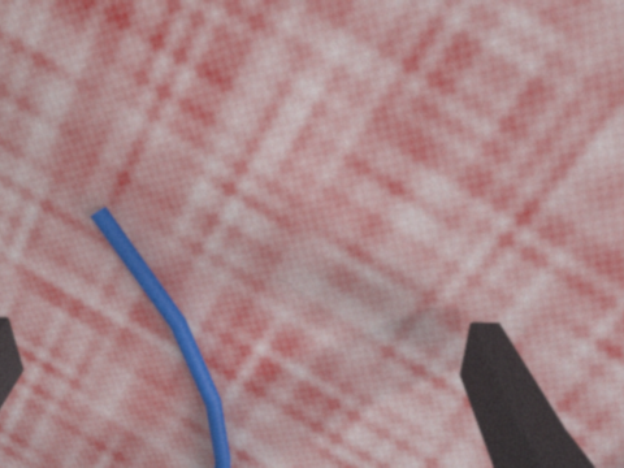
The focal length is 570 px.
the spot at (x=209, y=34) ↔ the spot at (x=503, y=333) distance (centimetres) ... 8.1
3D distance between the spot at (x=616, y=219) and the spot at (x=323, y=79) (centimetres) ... 6.3
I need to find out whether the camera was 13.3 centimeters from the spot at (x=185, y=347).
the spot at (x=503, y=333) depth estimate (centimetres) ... 11
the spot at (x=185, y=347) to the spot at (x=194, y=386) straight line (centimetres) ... 1.4
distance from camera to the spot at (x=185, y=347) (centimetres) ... 13
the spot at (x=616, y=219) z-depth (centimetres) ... 11.1
